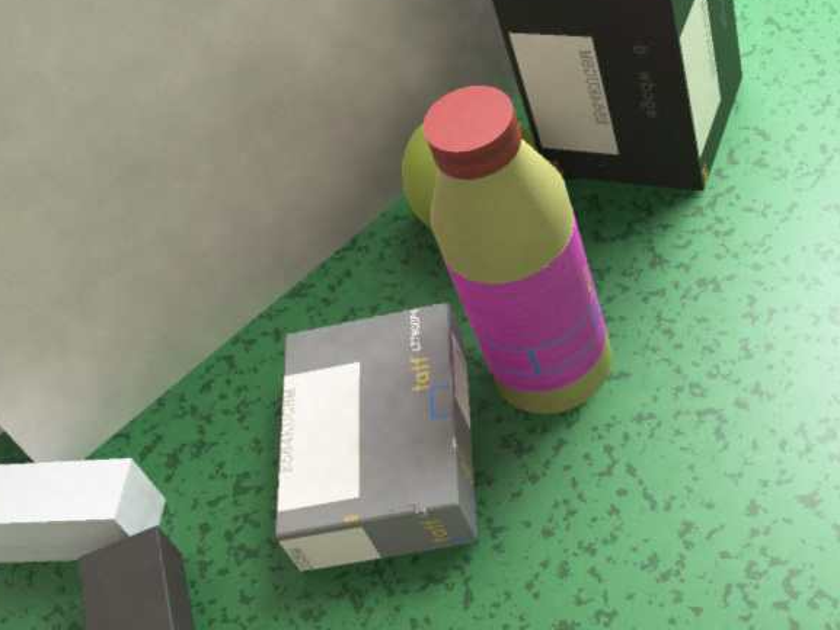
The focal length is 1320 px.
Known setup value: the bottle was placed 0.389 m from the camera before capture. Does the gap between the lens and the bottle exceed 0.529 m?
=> No
